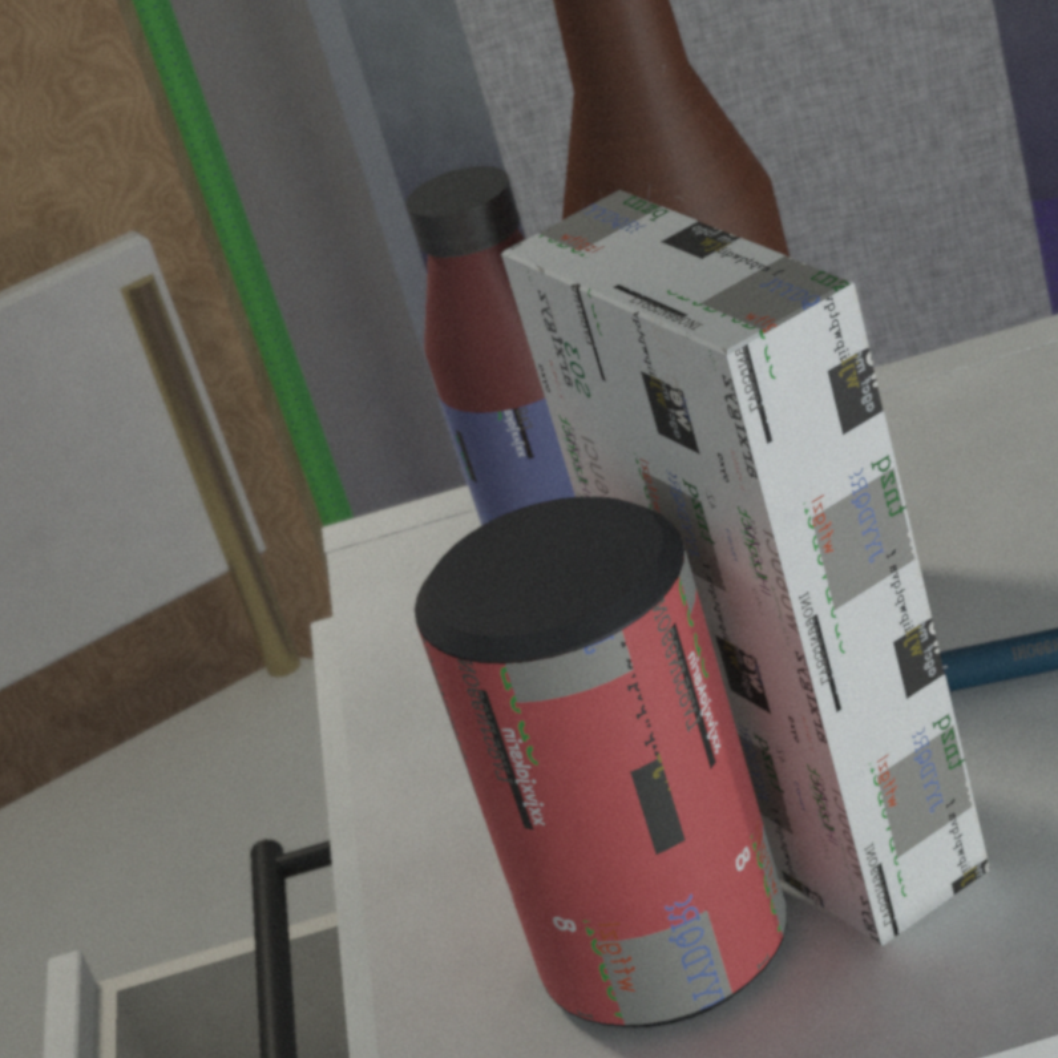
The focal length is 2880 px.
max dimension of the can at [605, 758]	133 mm.
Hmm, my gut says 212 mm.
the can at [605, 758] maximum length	133 mm.
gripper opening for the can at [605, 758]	64 mm.
